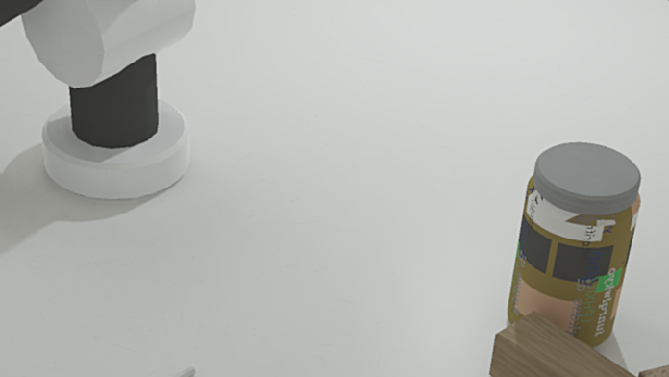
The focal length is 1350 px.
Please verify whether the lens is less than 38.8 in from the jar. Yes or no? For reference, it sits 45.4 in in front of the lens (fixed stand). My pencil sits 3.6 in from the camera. no
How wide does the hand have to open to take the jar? 3.8 in
